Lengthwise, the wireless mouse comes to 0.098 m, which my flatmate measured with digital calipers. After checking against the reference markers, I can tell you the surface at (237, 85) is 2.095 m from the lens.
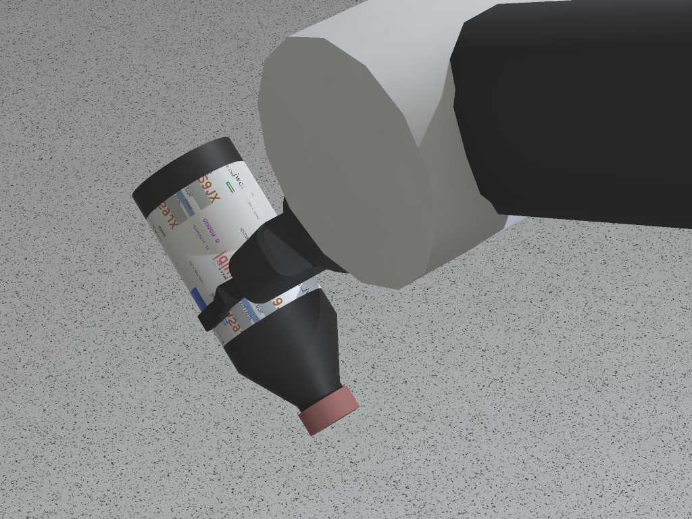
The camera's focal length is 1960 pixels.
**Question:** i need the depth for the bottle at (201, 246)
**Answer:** The camera is 0.774 m from the bottle at (201, 246).

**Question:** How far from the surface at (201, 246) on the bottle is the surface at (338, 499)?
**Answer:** It comes to 0.877 m.

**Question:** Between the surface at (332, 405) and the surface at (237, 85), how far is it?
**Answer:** Straight line: 1.344 m.

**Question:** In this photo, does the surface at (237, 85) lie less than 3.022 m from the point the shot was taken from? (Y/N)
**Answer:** Y

